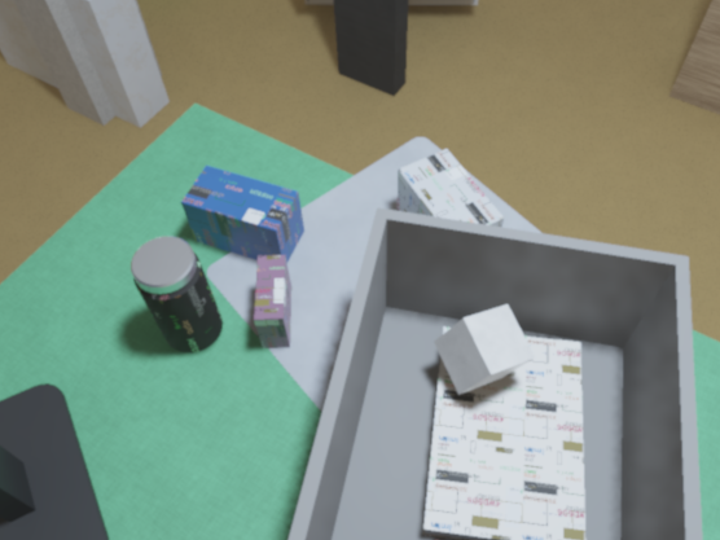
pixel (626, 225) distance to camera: 1827 millimetres.
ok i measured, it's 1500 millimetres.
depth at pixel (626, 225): 1500 millimetres.
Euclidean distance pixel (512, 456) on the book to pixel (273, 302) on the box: 243 millimetres.
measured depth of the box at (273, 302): 607 millimetres.
